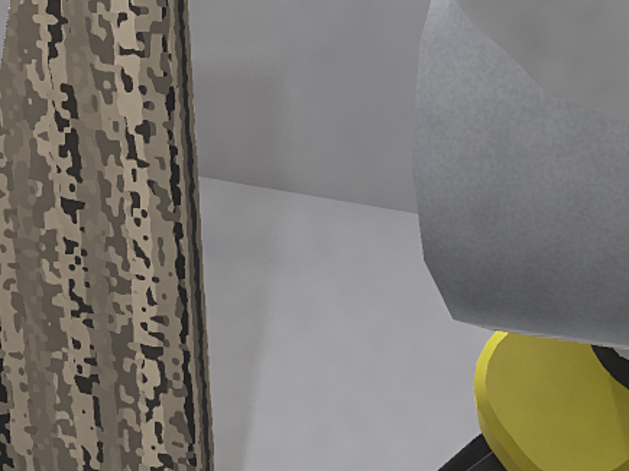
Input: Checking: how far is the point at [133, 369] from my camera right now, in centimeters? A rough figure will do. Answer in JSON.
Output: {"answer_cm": 238}
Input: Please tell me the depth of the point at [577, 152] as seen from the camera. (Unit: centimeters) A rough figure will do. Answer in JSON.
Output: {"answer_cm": 28}
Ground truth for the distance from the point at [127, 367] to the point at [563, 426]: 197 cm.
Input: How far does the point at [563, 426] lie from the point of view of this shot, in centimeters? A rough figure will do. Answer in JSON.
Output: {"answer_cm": 44}
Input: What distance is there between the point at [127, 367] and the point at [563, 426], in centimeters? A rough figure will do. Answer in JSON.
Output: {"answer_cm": 197}
